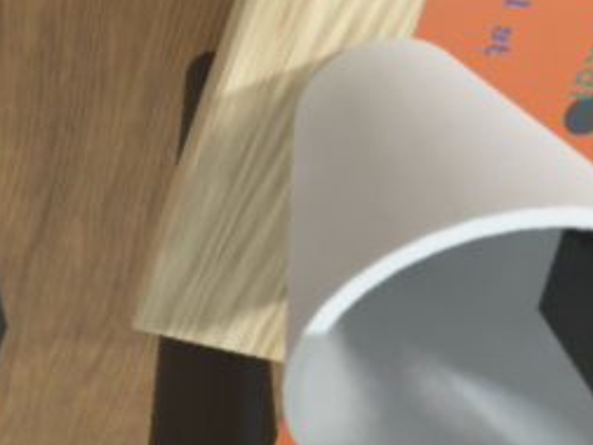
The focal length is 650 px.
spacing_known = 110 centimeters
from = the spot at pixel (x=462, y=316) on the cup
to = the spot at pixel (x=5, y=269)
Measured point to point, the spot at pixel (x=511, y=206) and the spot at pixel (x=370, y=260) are 2 centimeters apart.
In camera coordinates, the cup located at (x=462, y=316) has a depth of 16 centimeters.
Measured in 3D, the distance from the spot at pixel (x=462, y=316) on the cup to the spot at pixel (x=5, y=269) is 110 centimeters.
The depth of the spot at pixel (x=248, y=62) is 17 centimeters.
